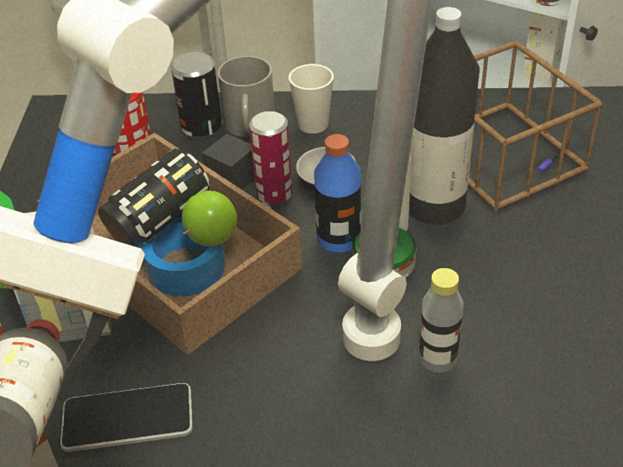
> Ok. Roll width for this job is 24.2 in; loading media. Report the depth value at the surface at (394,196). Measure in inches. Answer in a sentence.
Measured from the camera, the surface at (394,196) is 38.2 in away.
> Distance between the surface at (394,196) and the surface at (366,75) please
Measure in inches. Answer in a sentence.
A straight line from the surface at (394,196) to the surface at (366,75) would be 51.9 in long.
